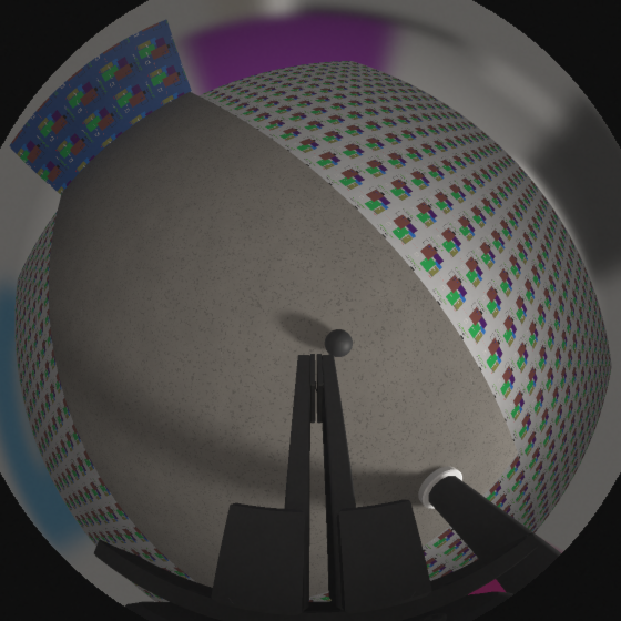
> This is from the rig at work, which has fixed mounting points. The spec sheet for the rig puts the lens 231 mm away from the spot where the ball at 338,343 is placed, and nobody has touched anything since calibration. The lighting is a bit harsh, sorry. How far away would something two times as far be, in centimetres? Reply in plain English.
Going by the figure you gave, it's 46.2 cm.
